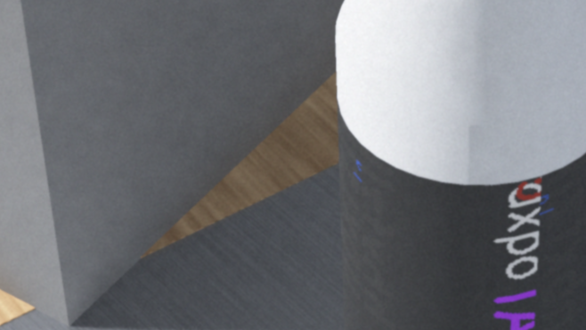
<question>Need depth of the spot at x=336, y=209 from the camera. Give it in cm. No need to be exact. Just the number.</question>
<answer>45</answer>
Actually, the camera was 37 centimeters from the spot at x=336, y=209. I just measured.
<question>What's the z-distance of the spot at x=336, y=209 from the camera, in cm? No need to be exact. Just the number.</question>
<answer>37</answer>
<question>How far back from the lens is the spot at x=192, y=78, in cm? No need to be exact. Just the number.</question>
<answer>36</answer>
